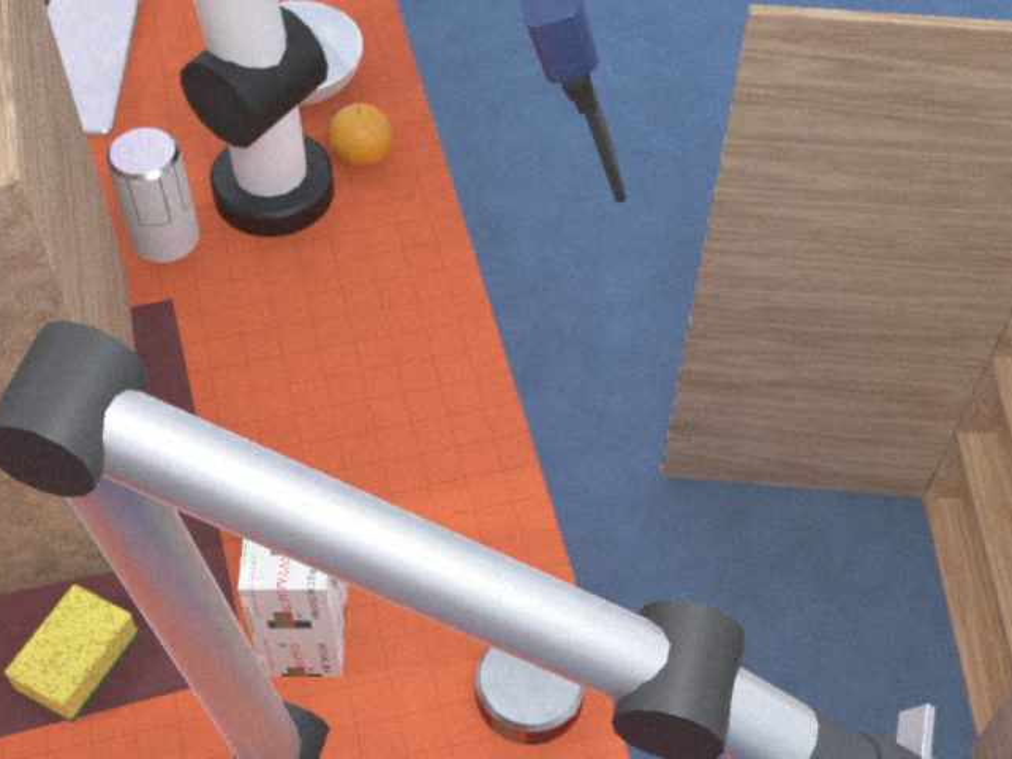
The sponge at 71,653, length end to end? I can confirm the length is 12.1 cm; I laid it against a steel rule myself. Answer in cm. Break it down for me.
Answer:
True size ≈ 12.1 cm (given)
Answer: 12.1 cm
